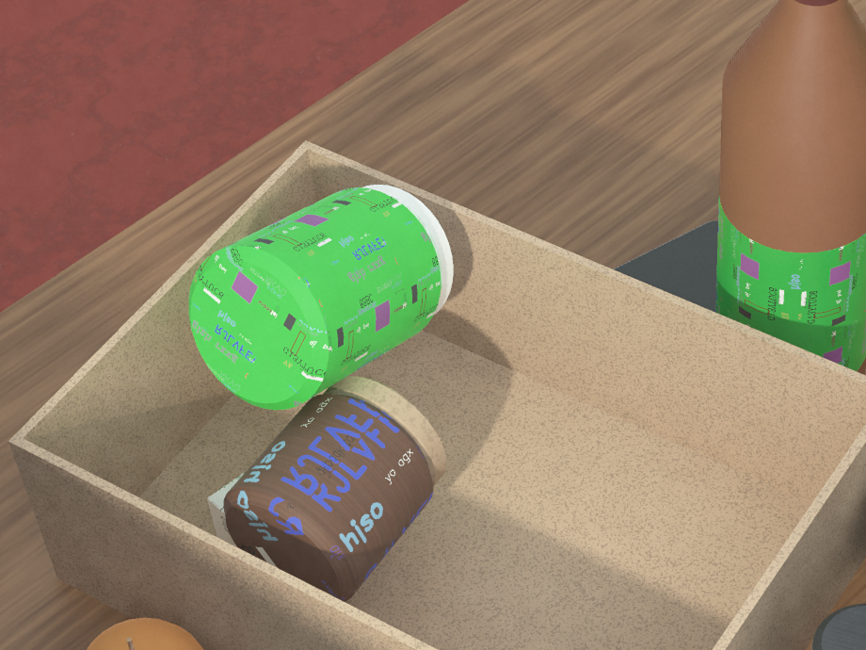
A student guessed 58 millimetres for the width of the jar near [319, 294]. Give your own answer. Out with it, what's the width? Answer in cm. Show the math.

Distance ≈ 114.4 cm
Edges: (280, 220), (364, 364)
Size in the image = √((364 - 280)² + (364 - 220)²) = 167 px
Focal length ≈ 2200 px
Real size = distance × size in the image / focal length = 114.4 × 167 / 2200 = 8.7 cm
